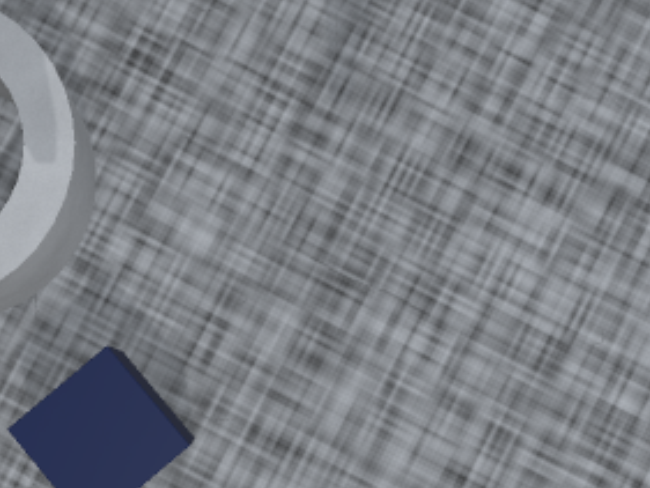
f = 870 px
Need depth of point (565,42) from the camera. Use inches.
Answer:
14.5 in
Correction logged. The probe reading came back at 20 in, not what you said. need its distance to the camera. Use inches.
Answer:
20 in
